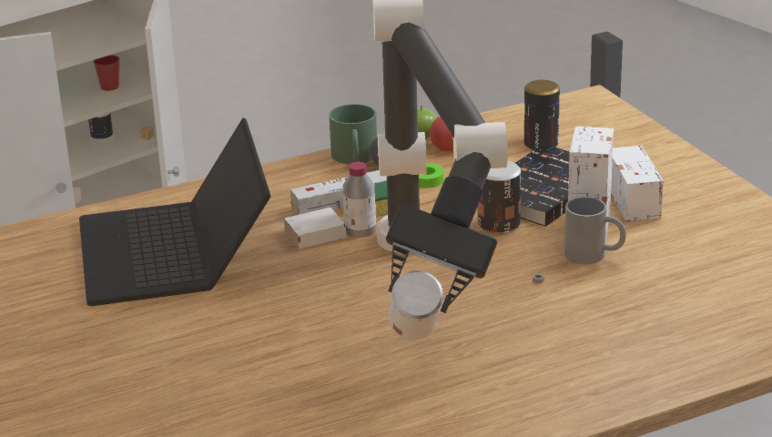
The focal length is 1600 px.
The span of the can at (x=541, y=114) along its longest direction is 0.12 metres.
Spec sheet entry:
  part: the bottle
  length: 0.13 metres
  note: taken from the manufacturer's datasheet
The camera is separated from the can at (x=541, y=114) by 2.96 metres.
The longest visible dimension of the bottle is 0.13 metres.
